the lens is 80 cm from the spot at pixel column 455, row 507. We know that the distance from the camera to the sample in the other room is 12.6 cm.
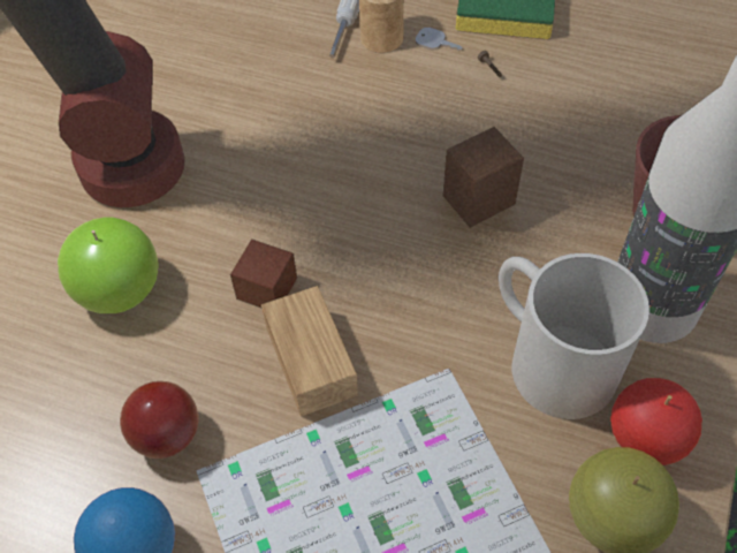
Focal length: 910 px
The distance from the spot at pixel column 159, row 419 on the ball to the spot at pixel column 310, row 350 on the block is 14.8 cm.
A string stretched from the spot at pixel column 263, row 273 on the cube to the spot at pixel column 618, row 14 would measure 59.2 cm.
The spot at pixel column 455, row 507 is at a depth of 80 cm.
